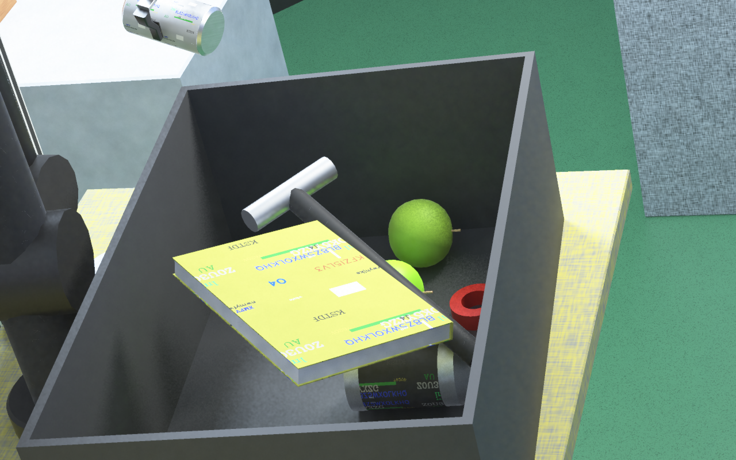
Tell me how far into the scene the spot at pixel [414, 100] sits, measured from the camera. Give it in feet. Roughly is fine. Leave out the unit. 7
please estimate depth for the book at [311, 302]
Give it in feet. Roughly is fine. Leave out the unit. 6
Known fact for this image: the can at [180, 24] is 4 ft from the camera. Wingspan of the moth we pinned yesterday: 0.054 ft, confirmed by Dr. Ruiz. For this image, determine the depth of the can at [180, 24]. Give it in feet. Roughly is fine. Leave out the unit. 4
